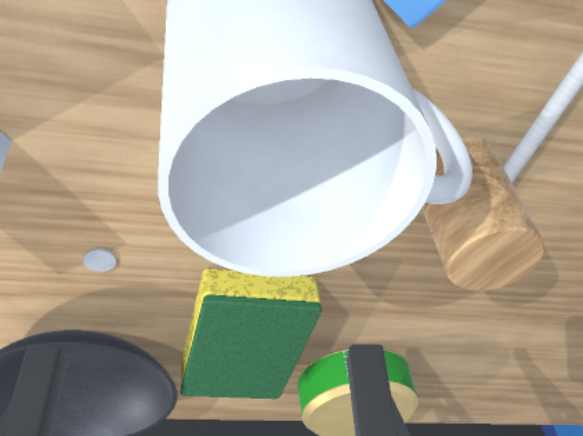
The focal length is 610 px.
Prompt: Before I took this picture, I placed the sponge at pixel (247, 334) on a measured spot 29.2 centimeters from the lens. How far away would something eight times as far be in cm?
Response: 233.6 centimetres

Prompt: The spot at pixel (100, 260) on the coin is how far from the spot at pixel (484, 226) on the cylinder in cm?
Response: 16.3 centimetres

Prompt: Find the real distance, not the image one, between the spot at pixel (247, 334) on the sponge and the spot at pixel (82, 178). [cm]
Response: 10.9 centimetres

